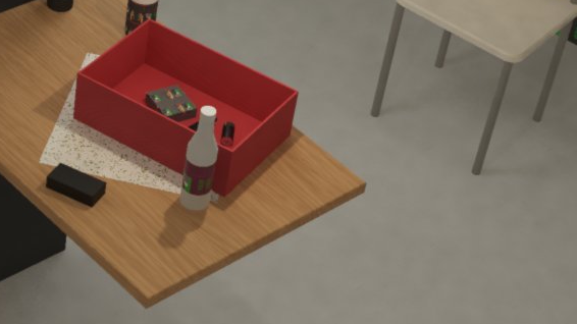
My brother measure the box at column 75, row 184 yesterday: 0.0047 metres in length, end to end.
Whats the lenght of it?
That 0.0047 metres doesn't fit this picture. I'd estimate 0.11 metres.
